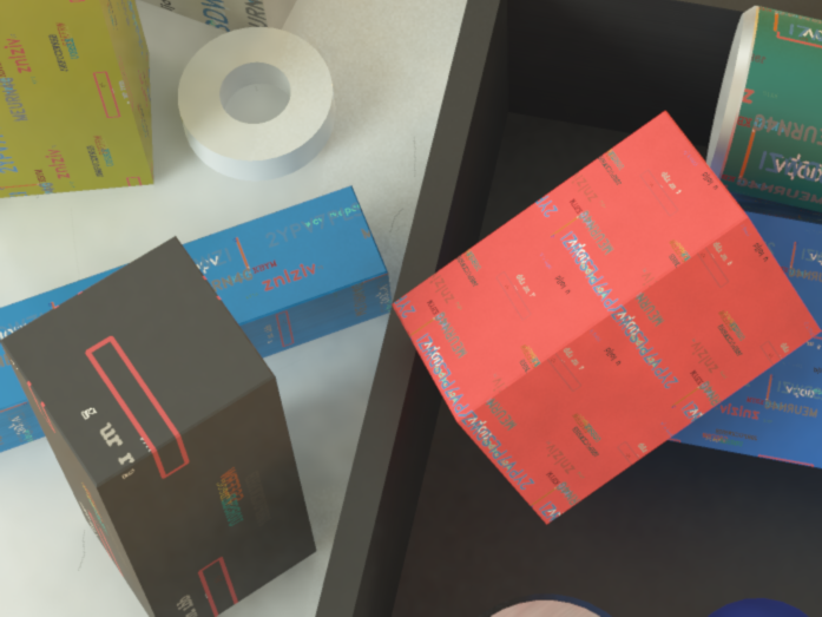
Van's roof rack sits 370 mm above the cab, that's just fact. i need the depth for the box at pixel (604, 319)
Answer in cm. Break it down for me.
True span ≈ 12.5 cm
Opposite edges: (457, 422), (747, 217)
Span in the image = √((747 − 457)² + (422 − 217)²) = 355 px
Focal length ≈ 2370 px
Depth = focal length × true span / span in the image = 2370 × 12.5 / 355 = 83.5 cm
